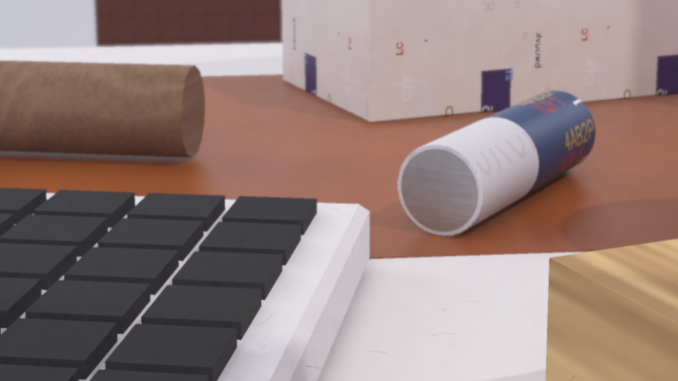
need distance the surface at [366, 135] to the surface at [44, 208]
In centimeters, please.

Around 15.2 centimeters.

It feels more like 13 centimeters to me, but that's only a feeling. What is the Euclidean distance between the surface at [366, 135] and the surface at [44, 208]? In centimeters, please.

Around 15.2 centimeters.

